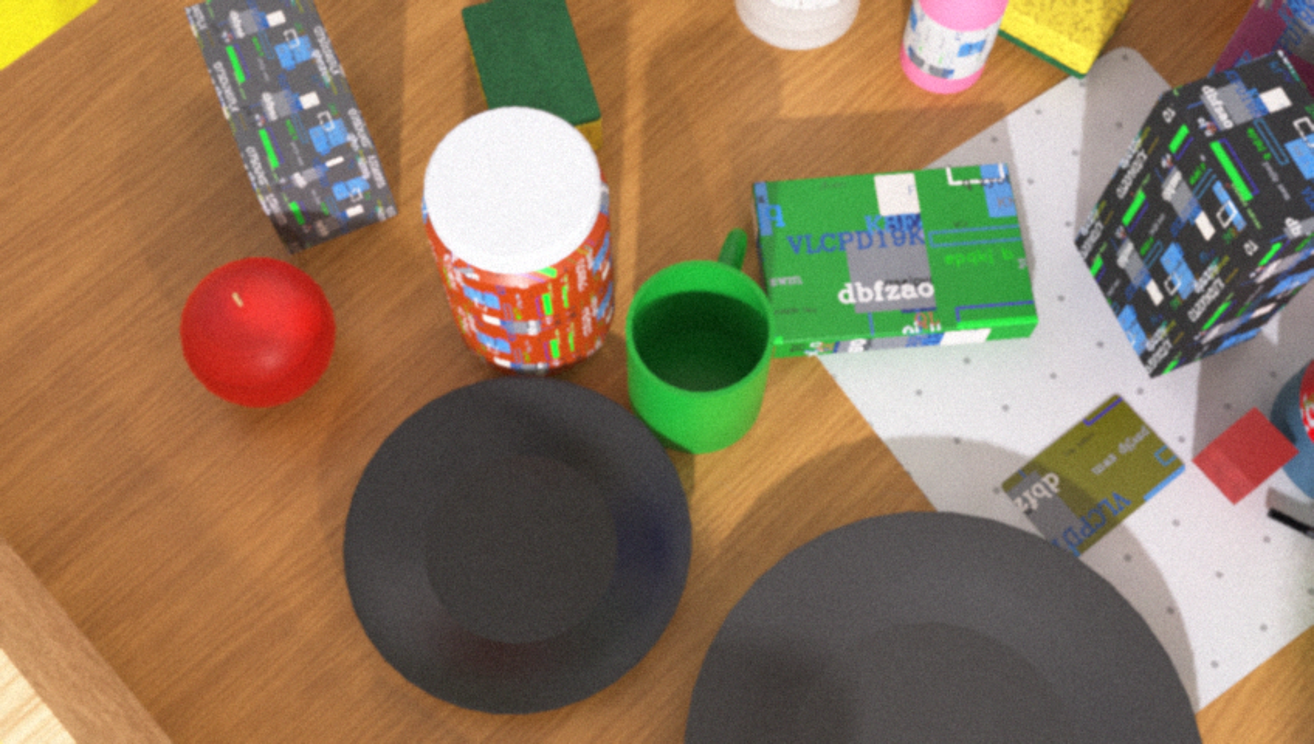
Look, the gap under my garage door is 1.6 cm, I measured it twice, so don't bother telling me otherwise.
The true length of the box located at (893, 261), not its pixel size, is 14.5 cm.
